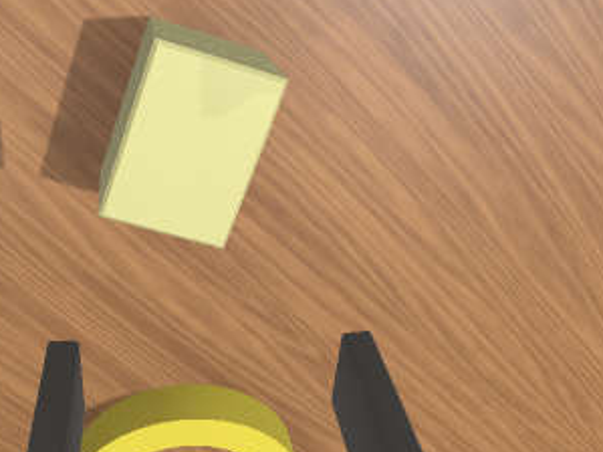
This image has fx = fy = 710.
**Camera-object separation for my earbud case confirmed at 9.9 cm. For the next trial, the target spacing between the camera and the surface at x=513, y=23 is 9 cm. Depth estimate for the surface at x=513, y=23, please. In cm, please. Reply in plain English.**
The camera sees the surface at x=513, y=23 at a depth of 27.2 centimeters.

